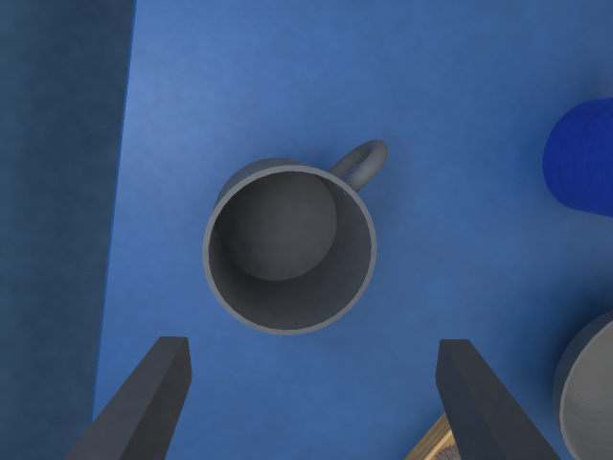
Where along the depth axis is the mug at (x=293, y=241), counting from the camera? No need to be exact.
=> 0.31 m
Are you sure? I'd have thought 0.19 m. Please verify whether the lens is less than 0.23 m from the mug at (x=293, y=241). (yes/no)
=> no
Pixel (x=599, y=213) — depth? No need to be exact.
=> 0.31 m
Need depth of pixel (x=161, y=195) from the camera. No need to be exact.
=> 0.29 m
